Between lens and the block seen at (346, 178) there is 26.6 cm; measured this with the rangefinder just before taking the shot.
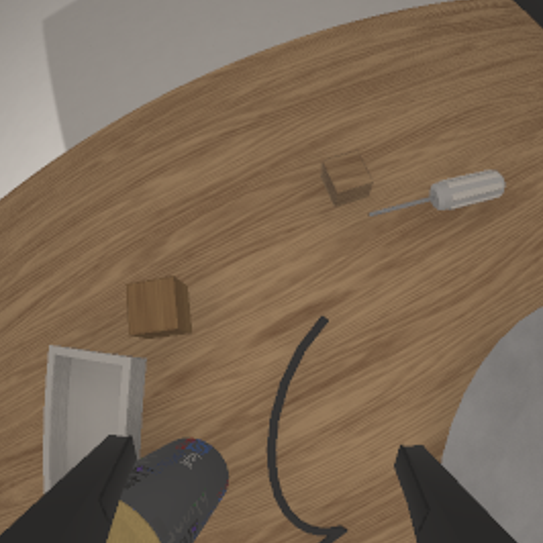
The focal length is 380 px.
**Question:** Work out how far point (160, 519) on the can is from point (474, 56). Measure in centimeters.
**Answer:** As the crow flies, point (160, 519) on the can to point (474, 56) is 47.8 cm.

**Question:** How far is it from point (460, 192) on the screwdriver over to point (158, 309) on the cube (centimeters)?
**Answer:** Straight-line distance, point (460, 192) on the screwdriver to point (158, 309) on the cube: 24 cm.

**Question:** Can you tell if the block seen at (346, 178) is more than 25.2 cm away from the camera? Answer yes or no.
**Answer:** Yes

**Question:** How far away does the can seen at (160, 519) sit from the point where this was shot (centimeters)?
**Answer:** The can seen at (160, 519) is at a depth of 12.7 cm.

